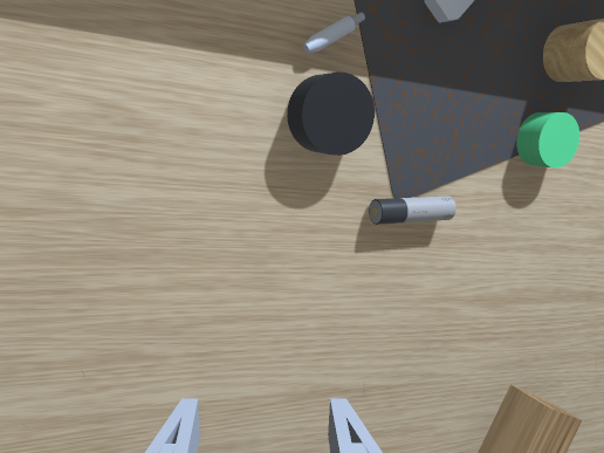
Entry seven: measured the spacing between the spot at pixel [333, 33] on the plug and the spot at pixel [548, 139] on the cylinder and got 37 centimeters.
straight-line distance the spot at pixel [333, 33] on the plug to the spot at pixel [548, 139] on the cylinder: 37 centimeters
